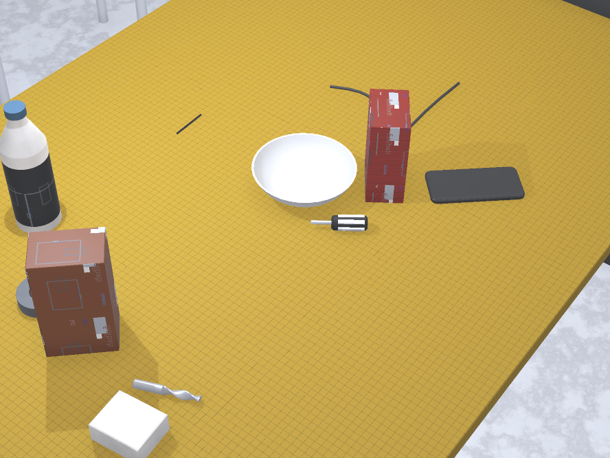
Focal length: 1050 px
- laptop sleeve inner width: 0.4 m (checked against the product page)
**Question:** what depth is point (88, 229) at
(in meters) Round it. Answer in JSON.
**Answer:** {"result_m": 1.4}

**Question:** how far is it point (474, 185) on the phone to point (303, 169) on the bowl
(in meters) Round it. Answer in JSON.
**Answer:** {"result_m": 0.3}

